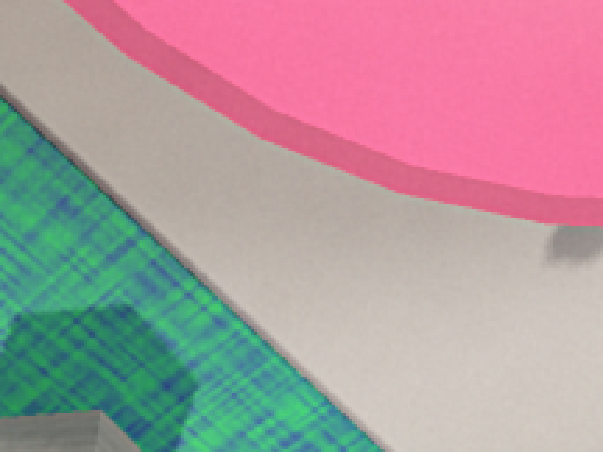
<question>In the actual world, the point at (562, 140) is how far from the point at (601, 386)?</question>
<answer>3.1 in</answer>
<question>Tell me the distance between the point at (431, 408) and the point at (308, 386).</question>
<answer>0.8 in</answer>
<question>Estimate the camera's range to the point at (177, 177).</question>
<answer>6.1 in</answer>
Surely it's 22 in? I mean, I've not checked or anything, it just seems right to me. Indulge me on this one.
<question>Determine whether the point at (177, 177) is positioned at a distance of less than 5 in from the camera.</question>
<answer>No</answer>
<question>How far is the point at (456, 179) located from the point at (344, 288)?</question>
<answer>2.6 in</answer>
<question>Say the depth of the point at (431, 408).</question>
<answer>6.9 in</answer>
